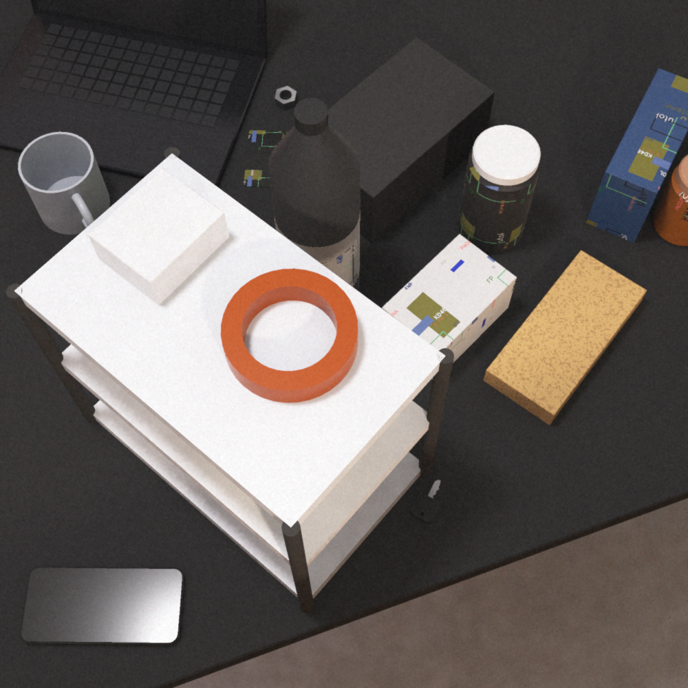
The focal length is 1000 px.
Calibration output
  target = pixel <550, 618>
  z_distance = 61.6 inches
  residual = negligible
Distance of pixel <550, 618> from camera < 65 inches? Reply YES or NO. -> YES.
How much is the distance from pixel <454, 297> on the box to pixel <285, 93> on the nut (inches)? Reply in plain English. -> I get 13.4 inches.
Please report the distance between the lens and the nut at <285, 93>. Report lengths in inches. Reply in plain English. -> That's 43.9 inches.
